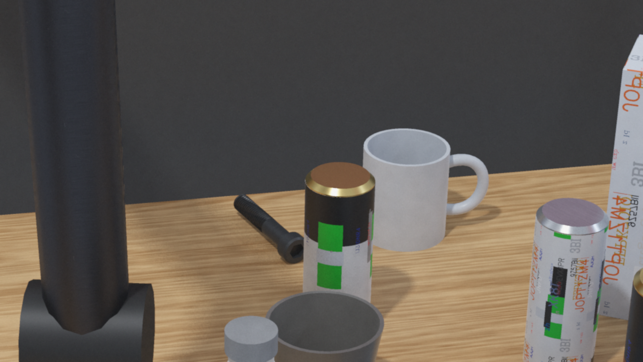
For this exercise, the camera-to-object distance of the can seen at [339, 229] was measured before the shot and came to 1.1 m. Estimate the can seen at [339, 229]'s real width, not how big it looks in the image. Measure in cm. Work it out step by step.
Distance ≈ 110.0 cm (given)
Opposite edges: (304, 230), (373, 233)
Apparent size = √((373 - 304)² + (233 - 230)²) = 69 px
Focal length ≈ 1700 px
Actual size = distance · apparent size / focal length = 110.0 · 69 / 1700 = 4.5 cm
